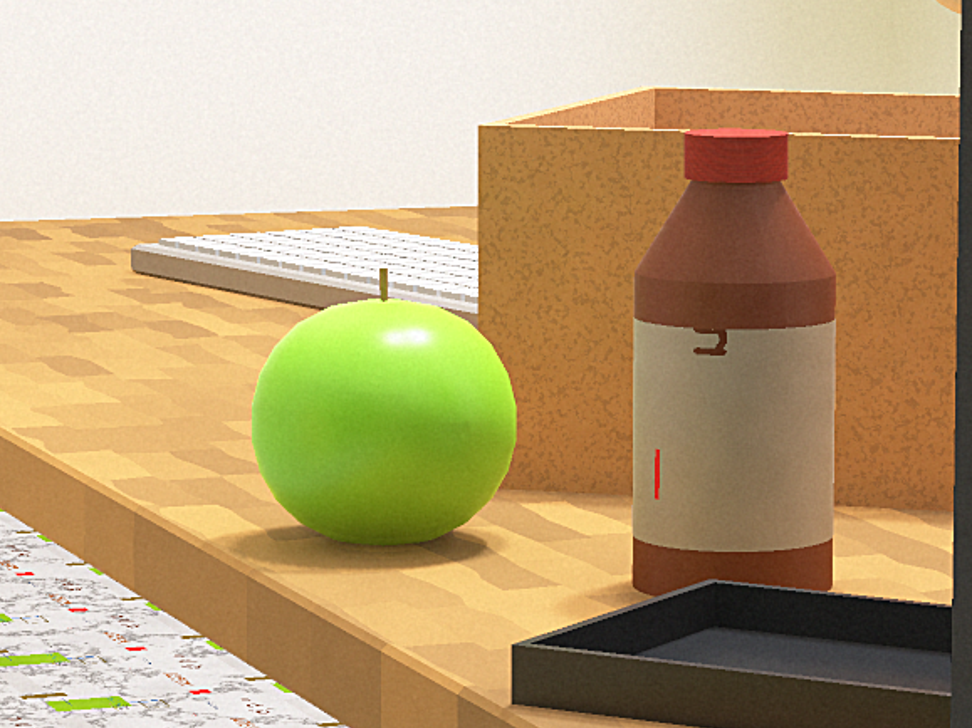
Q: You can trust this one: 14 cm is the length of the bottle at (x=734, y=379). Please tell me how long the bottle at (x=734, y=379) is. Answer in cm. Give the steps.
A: Real size ~ 14.0 cm (your figure)
Answer: 14.0 cm
